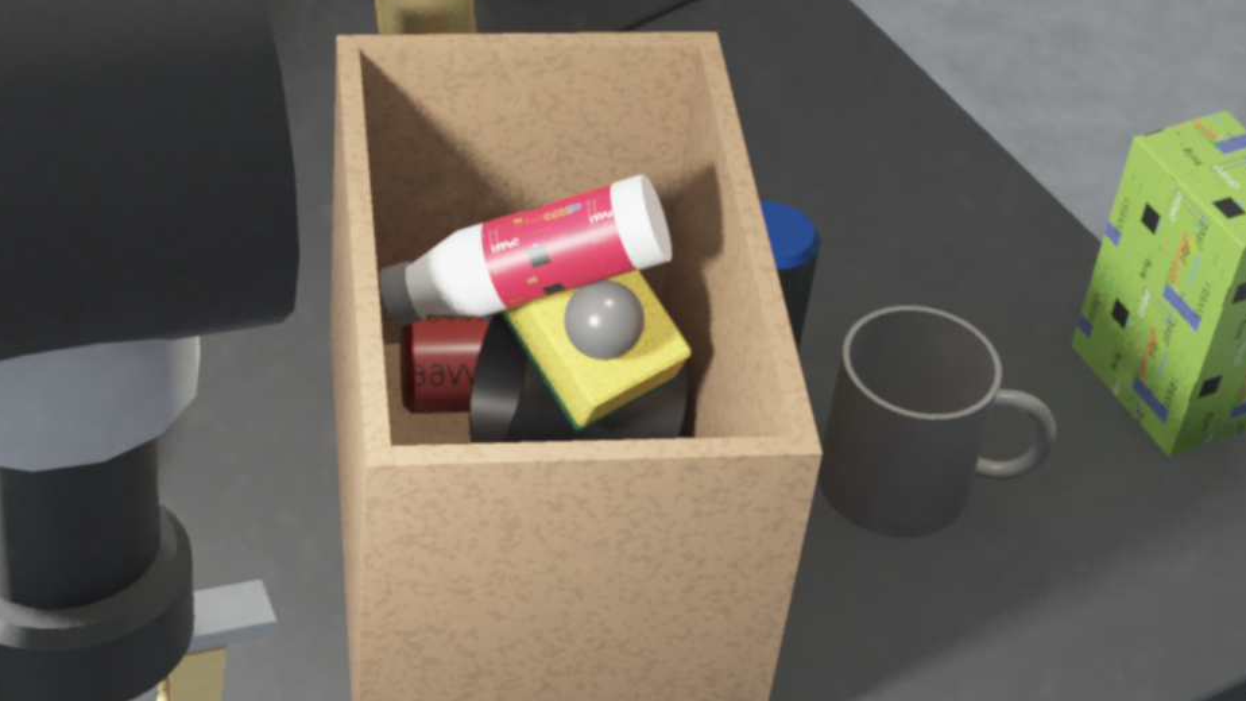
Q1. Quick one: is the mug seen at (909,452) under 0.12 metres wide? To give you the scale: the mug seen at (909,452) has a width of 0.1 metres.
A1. yes

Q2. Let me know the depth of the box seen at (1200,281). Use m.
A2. 1.1

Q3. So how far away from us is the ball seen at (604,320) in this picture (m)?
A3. 1

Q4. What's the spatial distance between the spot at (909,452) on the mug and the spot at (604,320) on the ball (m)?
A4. 0.17

